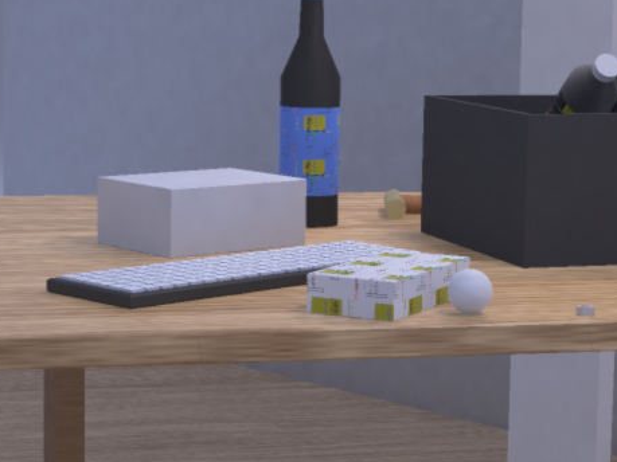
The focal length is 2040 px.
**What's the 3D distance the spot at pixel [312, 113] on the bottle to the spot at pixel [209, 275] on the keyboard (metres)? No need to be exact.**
0.5

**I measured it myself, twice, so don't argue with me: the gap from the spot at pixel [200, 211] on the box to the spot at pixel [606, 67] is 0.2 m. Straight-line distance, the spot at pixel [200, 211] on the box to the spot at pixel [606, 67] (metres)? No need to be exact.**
0.2

